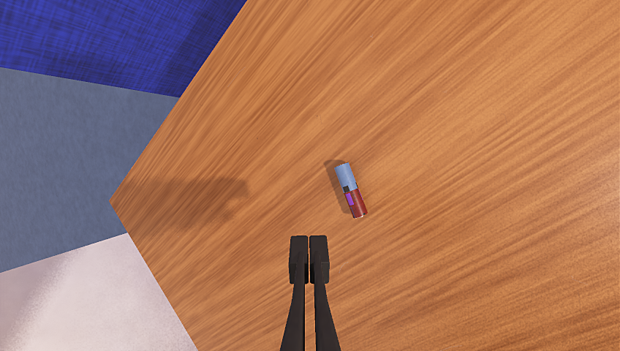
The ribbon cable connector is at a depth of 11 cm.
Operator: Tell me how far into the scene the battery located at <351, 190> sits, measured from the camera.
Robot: The camera is 23.2 cm from the battery located at <351, 190>.
